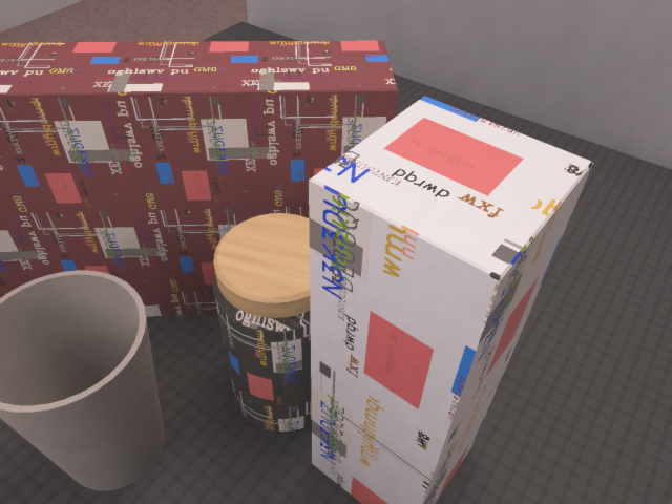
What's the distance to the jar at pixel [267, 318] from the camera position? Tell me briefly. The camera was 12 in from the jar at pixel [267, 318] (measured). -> From what you told me, 12 in.
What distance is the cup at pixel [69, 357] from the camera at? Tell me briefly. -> That's 14 in.
